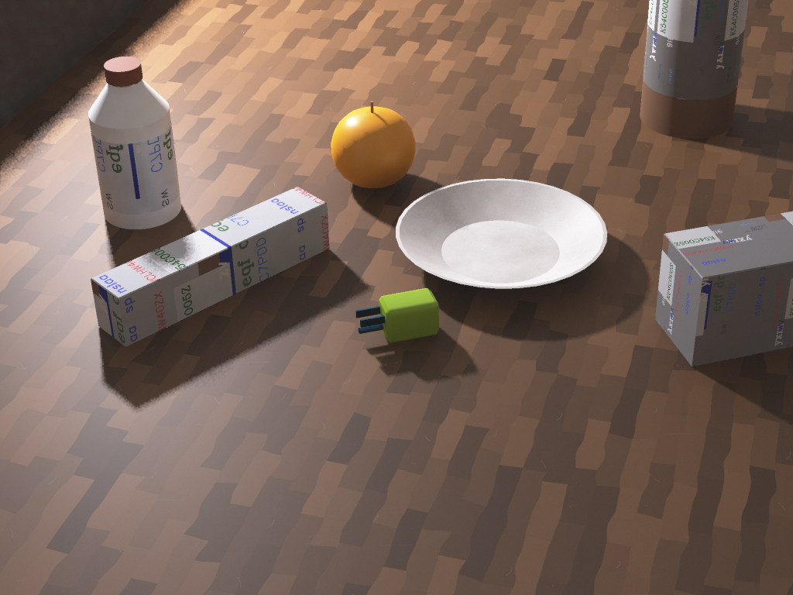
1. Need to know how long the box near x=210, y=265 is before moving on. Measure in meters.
0.205
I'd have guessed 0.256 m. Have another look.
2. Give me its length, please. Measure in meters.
0.205
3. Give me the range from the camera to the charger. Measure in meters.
1.042
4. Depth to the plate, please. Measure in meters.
1.175
